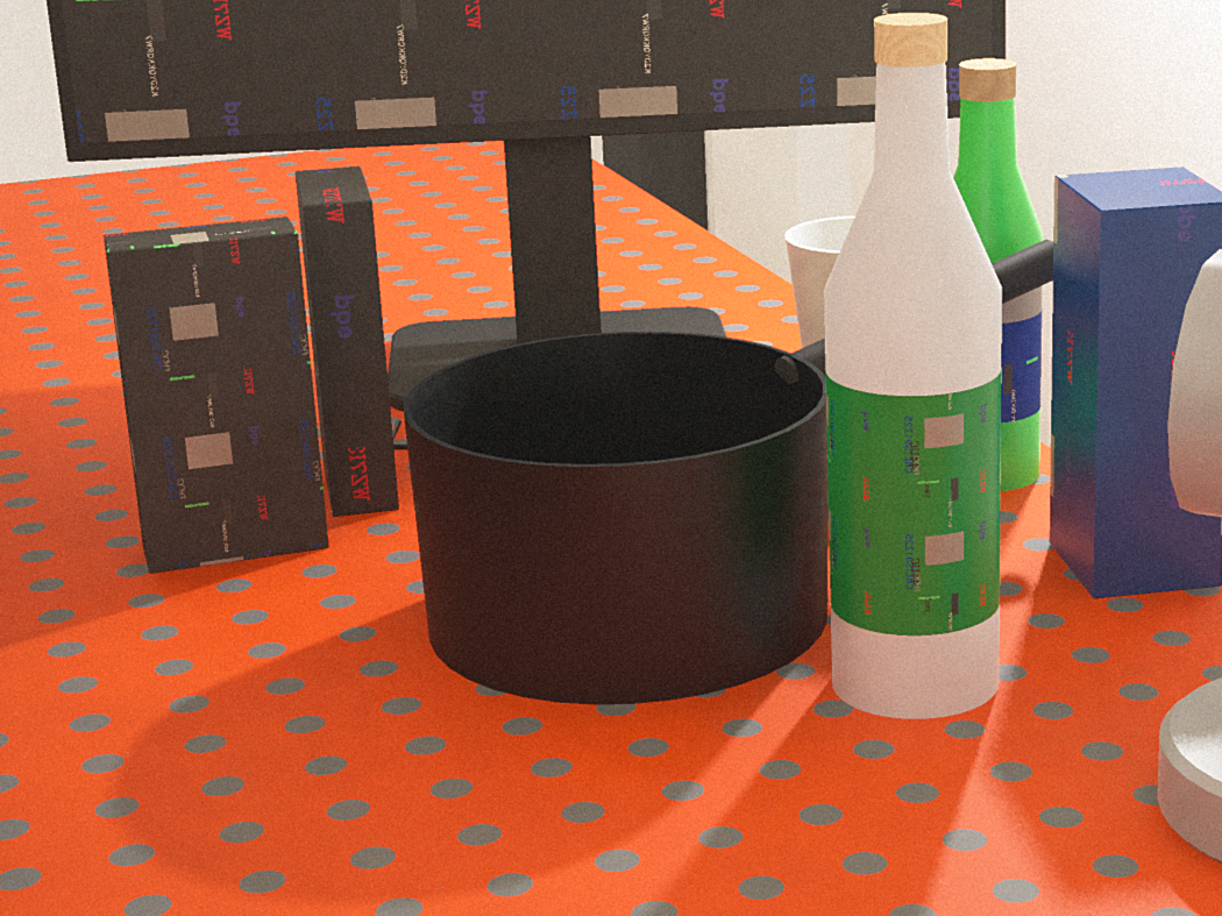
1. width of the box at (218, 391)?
Around 9.3 centimeters
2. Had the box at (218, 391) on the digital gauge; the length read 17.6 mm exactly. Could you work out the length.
About 17.6 centimeters, going by the photo. Is 17.6 mm a typo?
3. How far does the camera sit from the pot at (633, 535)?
Around 103.4 centimeters
